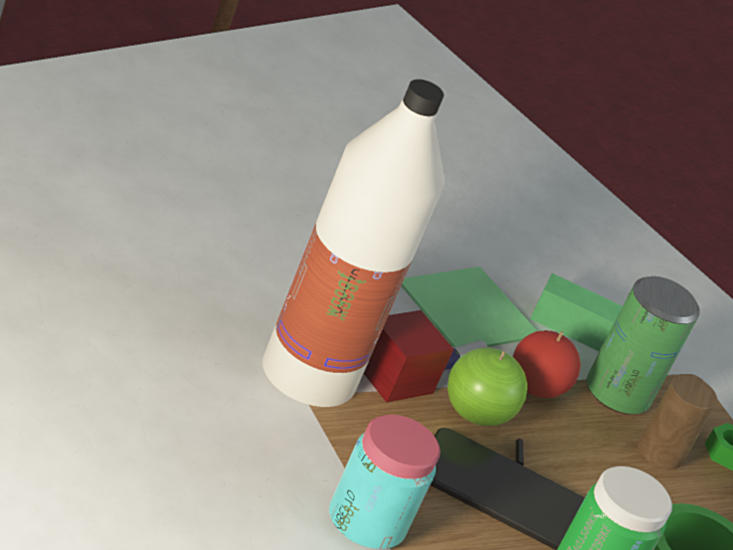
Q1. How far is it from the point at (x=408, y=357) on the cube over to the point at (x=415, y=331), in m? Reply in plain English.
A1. About 0.04m.

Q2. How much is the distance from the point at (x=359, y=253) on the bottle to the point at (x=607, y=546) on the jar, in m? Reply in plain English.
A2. Looks like 0.31m.

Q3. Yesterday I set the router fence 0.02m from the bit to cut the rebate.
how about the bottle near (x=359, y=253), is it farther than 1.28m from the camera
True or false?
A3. True.

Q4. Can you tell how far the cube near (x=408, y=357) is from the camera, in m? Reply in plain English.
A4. Estimated at 1.88m.

